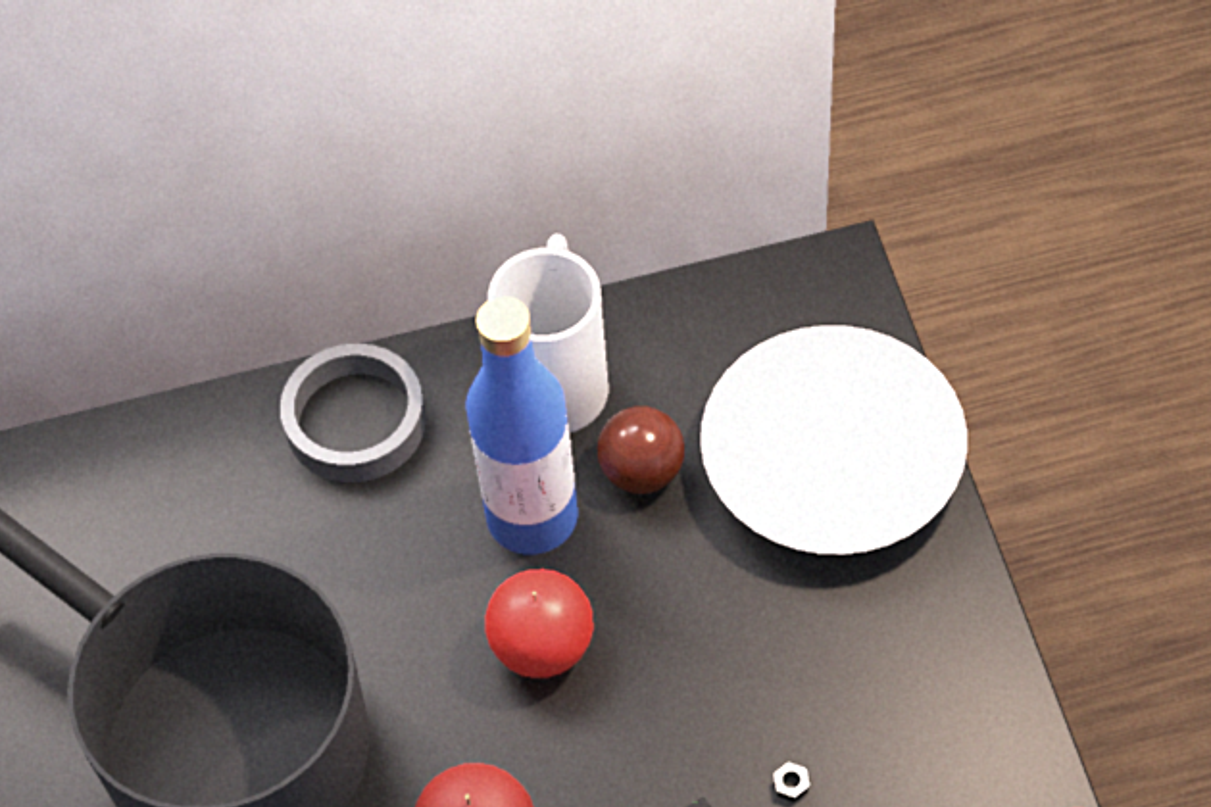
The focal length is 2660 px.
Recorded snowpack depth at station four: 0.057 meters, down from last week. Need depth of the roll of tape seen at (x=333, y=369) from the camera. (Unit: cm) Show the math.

Physical size ~ 9.2 cm
Endpoints: (286, 429), (422, 395)
Size in the image = sqrt((422 - 286)**2 + (429 - 395)**2) = 140 px
Depth = focal length * physical size / size in the image = 2660 * 9.2 / 140 = 174.8 cm
